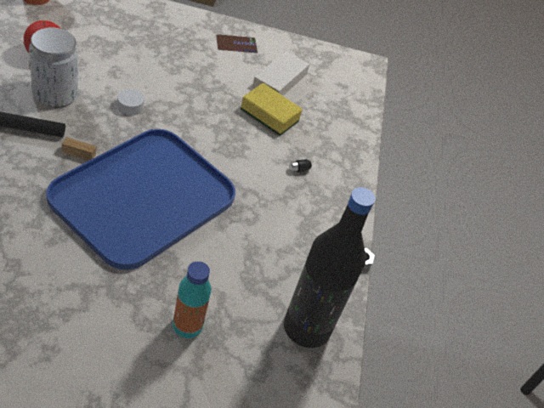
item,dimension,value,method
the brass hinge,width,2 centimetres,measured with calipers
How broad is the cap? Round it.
5 centimetres
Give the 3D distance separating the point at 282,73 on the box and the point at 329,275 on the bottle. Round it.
63 centimetres
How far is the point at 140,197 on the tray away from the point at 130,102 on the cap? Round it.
22 centimetres
